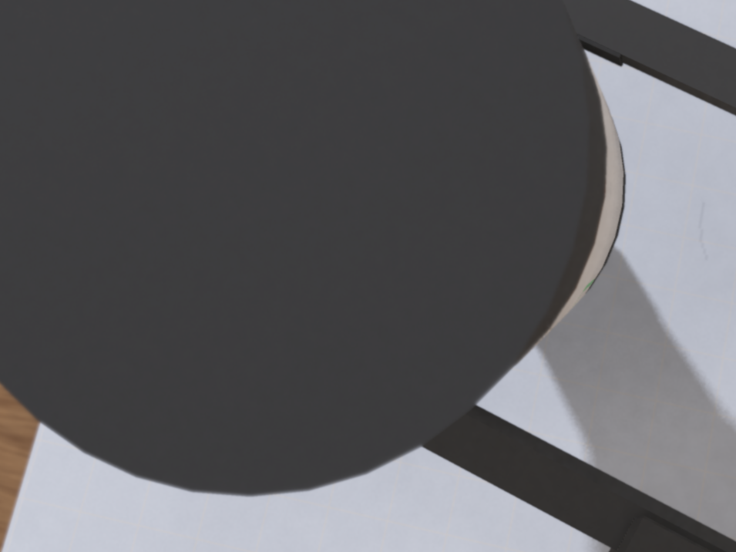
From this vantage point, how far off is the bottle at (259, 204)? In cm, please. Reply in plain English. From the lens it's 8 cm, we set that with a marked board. The answer is 8 cm.
